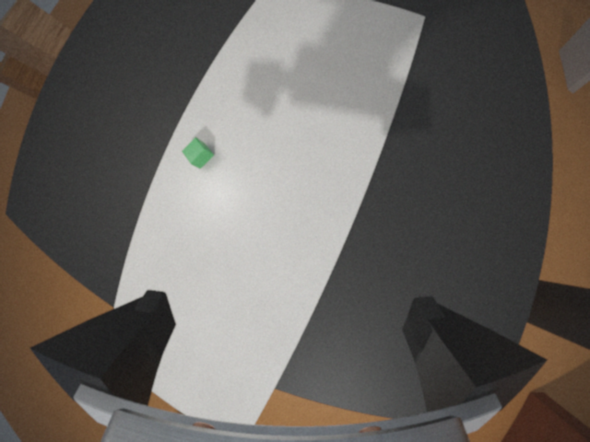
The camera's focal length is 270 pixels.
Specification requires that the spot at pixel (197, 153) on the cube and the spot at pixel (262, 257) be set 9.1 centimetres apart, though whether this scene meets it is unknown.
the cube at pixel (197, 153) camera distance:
23.4 centimetres
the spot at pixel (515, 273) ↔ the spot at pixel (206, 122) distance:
34.9 centimetres
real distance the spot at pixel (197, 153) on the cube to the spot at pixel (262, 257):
11.4 centimetres
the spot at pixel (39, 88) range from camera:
131.7 centimetres
